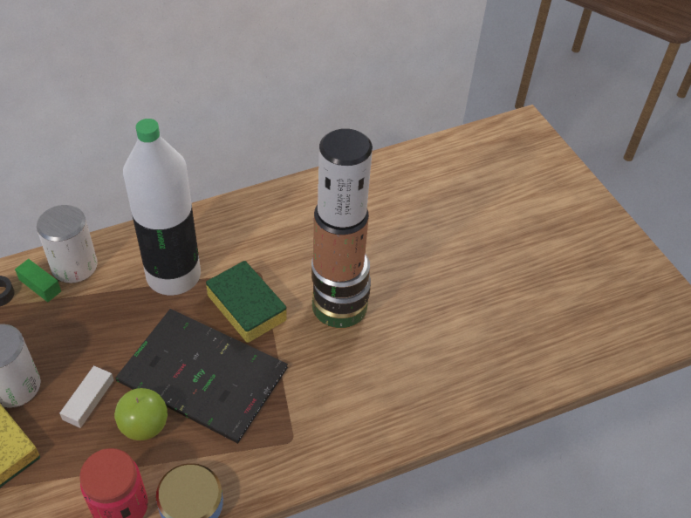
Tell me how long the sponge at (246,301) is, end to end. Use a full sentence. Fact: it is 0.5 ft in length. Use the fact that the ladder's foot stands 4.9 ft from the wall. The longest visible dimension of the sponge at (246,301) is 0.5 ft.
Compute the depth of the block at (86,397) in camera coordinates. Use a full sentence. The block at (86,397) sits 5.1 ft from the camera.
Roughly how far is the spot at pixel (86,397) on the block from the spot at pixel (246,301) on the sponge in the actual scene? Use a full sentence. From the spot at pixel (86,397) on the block to the spot at pixel (246,301) on the sponge it is 1.1 ft.
